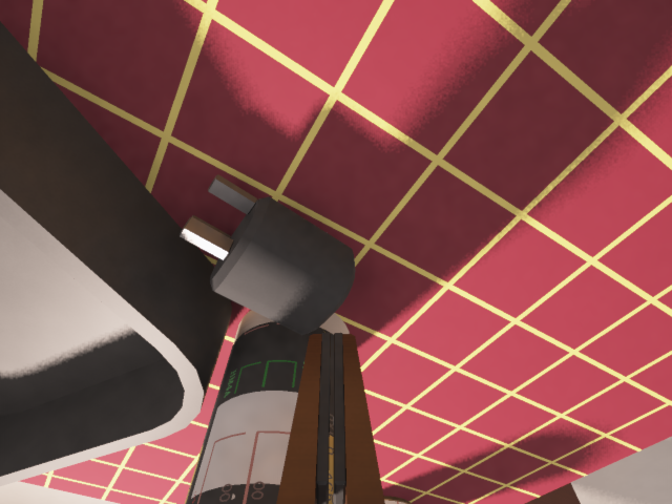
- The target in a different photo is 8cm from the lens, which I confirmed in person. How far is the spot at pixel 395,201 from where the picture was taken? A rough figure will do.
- About 15cm.
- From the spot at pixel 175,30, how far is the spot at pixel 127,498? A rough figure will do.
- About 37cm.
